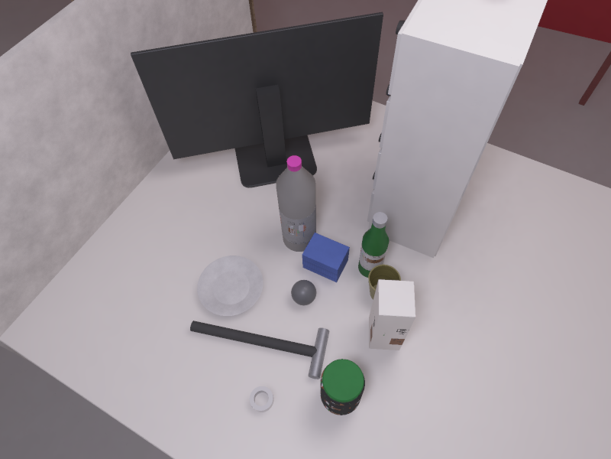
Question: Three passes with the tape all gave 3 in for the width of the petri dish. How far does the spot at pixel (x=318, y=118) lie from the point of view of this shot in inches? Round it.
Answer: The spot at pixel (x=318, y=118) sits 50 in from the camera.

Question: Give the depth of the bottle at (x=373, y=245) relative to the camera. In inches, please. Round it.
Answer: The camera sees the bottle at (x=373, y=245) at a depth of 41 in.

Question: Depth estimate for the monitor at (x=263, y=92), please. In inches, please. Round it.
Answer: In camera coordinates, the monitor at (x=263, y=92) has a depth of 44 in.

